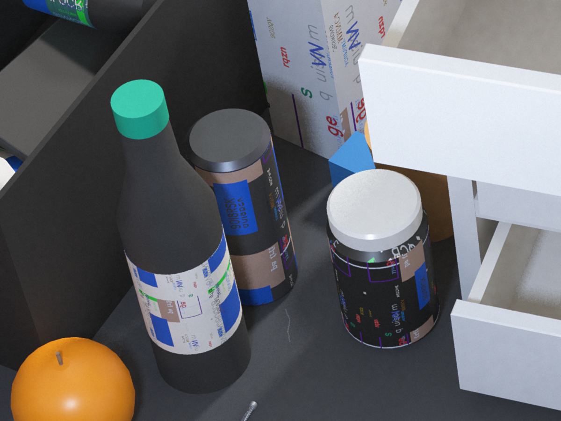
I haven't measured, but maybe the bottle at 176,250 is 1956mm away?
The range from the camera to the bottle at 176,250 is 1316mm.
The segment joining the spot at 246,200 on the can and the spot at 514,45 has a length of 266mm.
